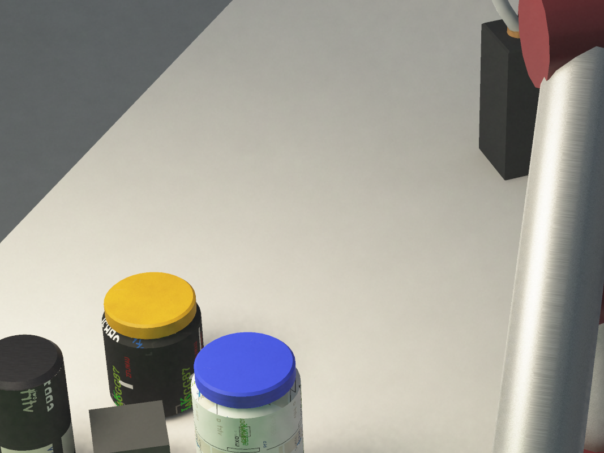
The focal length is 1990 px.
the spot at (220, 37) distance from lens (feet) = 7
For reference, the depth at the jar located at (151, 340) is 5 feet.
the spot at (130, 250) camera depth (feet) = 6
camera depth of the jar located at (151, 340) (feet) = 5
